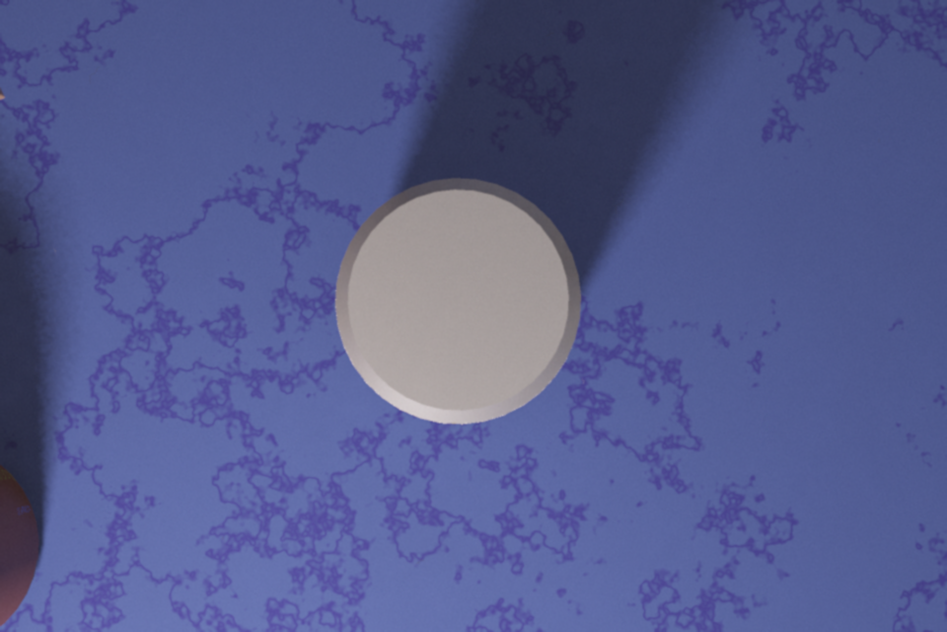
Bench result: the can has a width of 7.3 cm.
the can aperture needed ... 7.3 cm.
